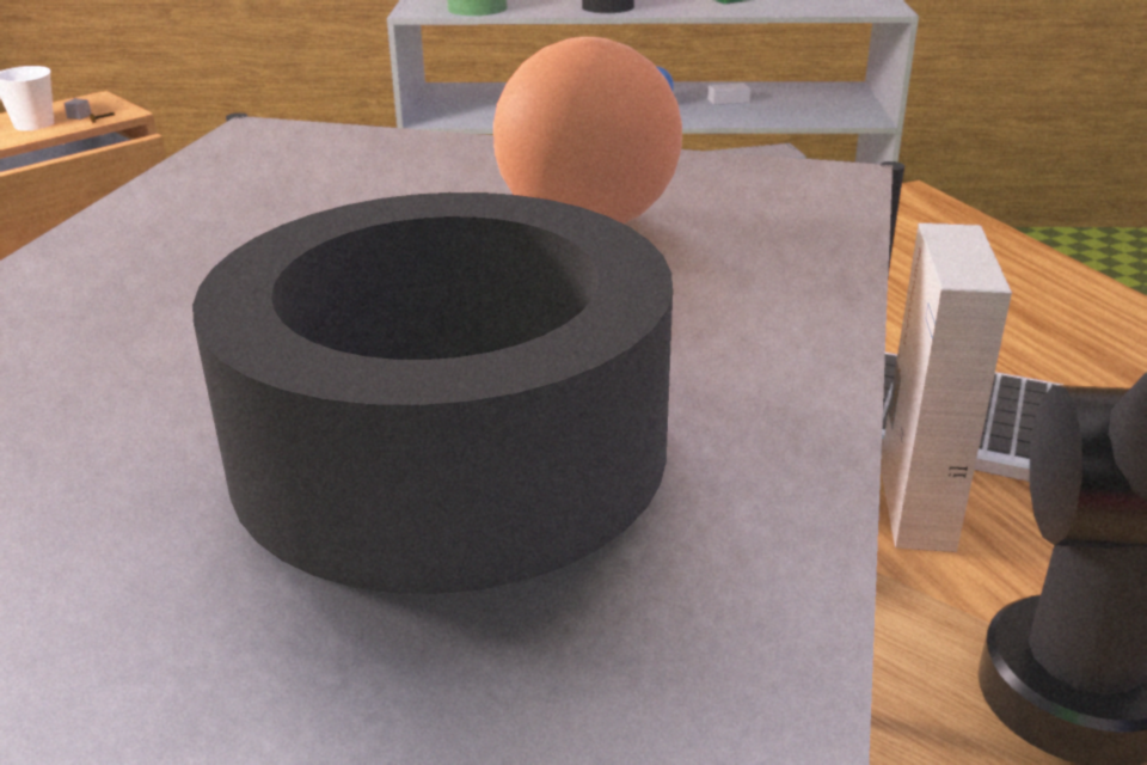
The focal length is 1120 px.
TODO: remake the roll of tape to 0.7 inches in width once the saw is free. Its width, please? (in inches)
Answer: around 4 inches
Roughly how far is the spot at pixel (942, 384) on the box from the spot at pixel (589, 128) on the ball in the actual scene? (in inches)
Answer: around 15.3 inches
